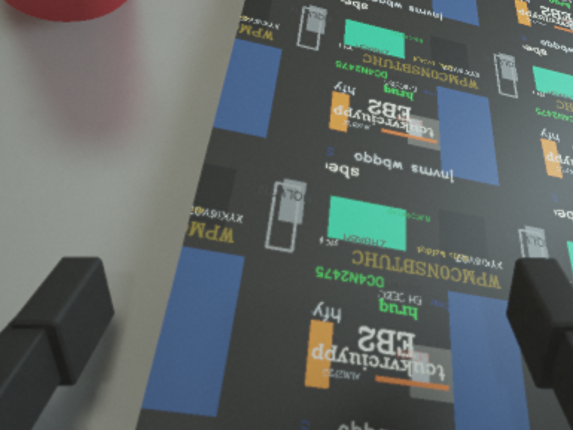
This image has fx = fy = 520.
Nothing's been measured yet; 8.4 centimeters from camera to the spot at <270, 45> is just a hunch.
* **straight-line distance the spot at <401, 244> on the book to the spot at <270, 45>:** 7.2 centimeters.
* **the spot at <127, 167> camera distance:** 14.3 centimeters.
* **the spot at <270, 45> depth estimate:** 15.6 centimeters.
